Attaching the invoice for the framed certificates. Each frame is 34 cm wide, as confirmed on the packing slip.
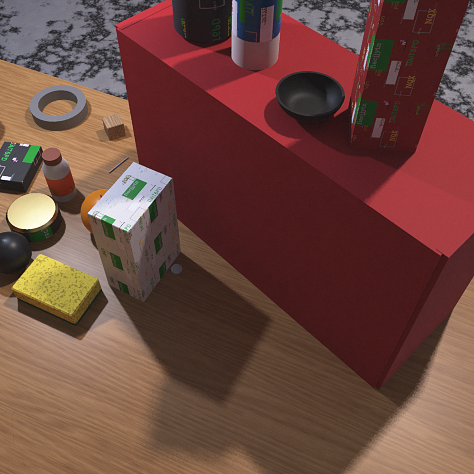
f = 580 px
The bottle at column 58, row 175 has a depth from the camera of 96.8 cm.
